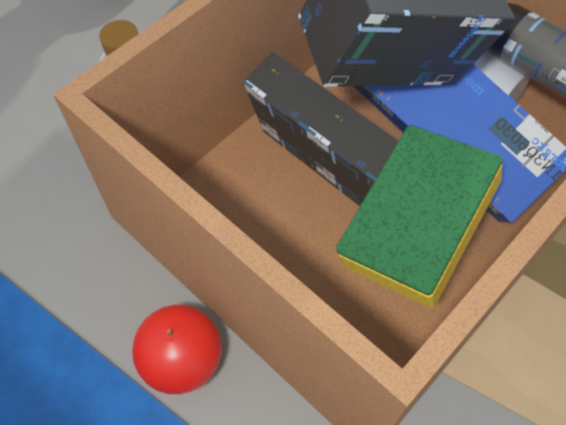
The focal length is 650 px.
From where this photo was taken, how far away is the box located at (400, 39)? approx. 16.8 in
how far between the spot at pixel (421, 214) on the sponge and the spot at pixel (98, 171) approx. 9.5 in
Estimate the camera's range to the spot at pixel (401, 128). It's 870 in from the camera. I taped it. I think there's been a mix-up: it looks like 22.6 in, not 870 in.
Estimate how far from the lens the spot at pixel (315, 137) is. approx. 20.2 in
